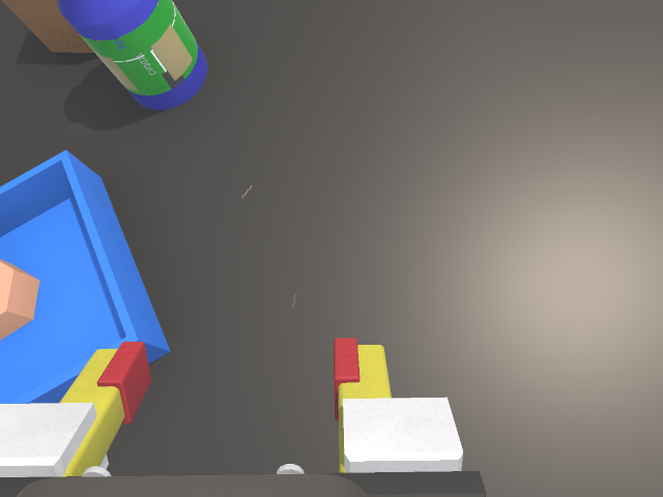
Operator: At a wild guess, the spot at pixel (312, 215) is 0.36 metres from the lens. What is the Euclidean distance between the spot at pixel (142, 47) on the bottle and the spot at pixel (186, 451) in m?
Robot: 0.207 metres.
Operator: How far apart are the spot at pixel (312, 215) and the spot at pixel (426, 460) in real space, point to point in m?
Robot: 0.199 metres.
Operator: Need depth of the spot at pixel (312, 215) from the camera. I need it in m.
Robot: 0.289 metres.
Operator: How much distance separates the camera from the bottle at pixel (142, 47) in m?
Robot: 0.283 metres.
